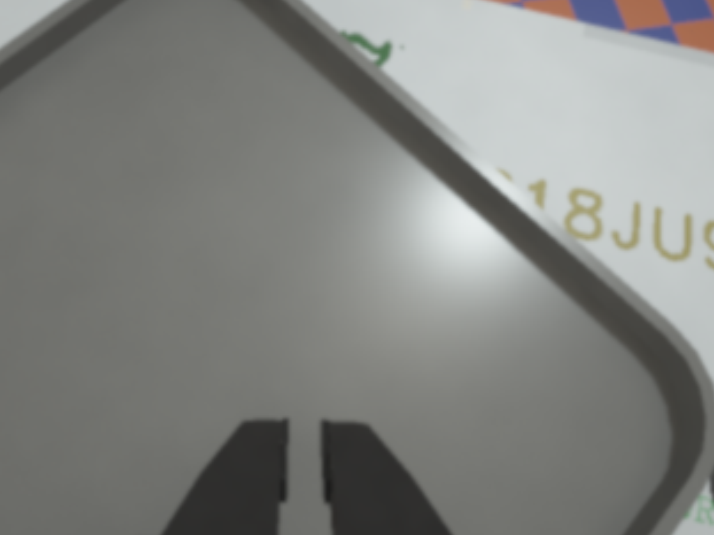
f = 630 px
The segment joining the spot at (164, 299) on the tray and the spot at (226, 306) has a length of 2 cm.
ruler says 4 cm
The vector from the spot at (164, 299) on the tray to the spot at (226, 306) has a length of 4 cm.
